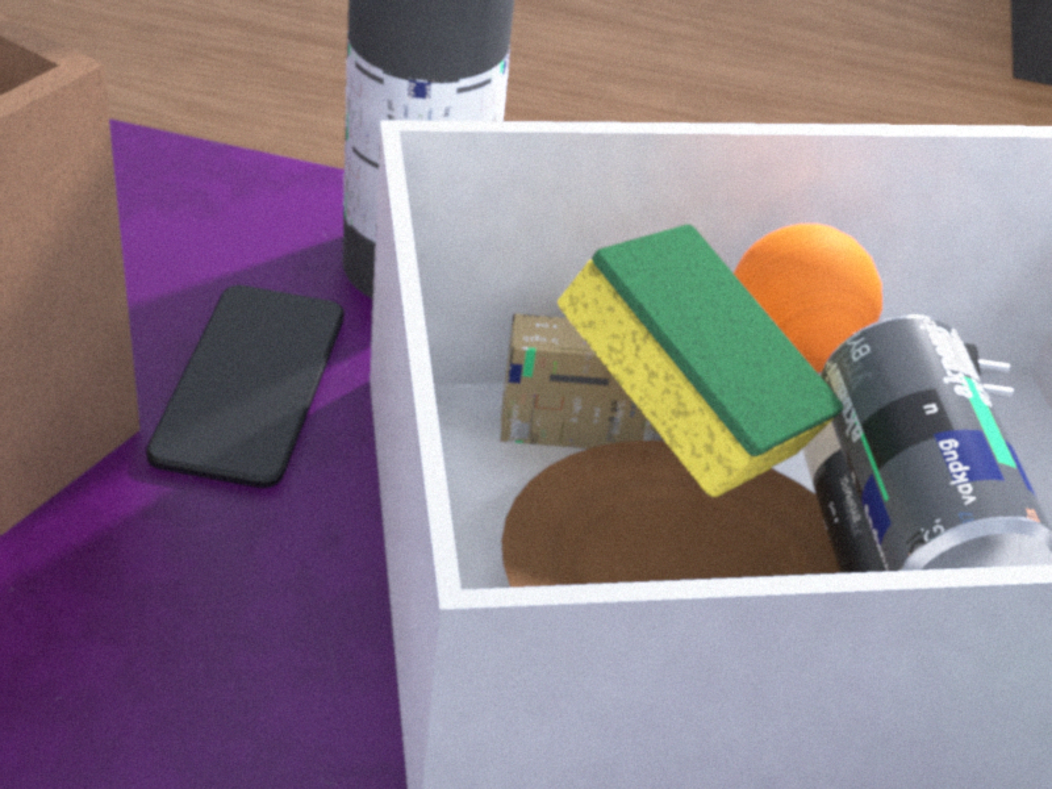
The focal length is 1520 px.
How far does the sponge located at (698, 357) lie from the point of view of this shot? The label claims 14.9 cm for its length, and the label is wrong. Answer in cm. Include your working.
Real size ≈ 11.7 cm
Edge pixels: (612, 245), (784, 460)
Apparent size = √((784 - 612)² + (460 - 245)²) = 275 px
Depth = focal length × real size / apparent size = 1520 × 11.7 / 275 = 64.7 cm
